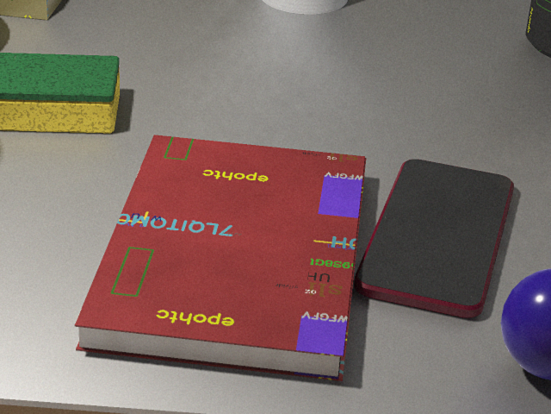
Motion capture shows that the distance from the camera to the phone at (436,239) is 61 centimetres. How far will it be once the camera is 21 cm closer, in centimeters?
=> That comes to 40 cm.
